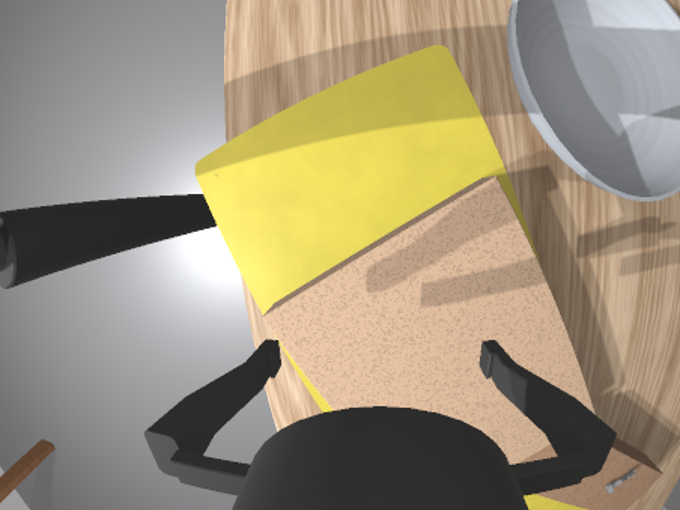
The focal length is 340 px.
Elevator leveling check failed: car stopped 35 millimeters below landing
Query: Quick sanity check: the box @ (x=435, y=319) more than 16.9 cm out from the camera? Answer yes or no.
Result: yes
